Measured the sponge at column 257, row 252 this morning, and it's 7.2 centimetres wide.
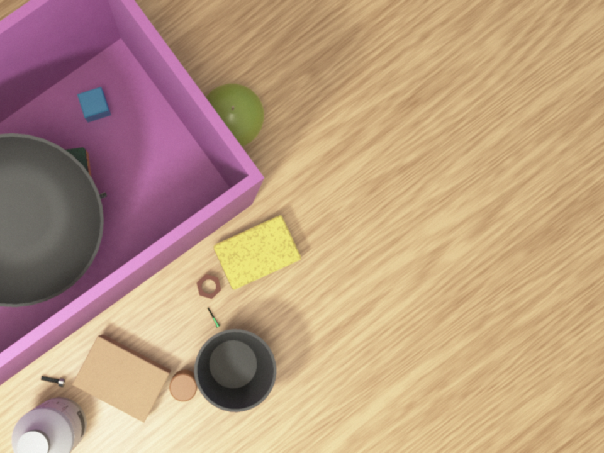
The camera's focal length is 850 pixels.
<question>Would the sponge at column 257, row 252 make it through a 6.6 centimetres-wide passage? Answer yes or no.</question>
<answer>no</answer>
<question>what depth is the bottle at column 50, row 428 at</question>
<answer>The depth is 112.5 centimetres.</answer>
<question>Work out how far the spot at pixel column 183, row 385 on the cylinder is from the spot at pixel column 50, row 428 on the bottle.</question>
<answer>It comes to 19.9 centimetres.</answer>
